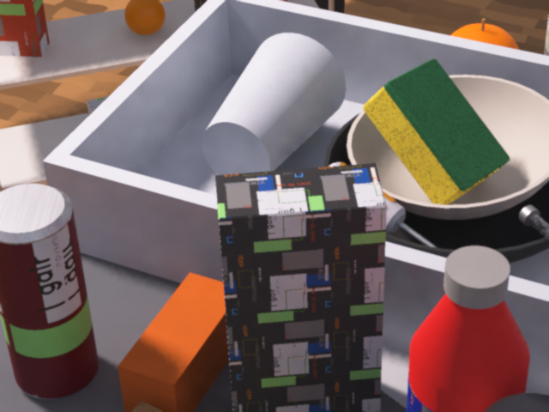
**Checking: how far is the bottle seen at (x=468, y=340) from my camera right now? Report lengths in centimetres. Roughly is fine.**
58

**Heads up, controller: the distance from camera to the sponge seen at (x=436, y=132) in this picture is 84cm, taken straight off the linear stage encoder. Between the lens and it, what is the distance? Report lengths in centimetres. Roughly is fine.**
84

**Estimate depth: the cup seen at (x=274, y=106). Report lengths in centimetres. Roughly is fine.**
90

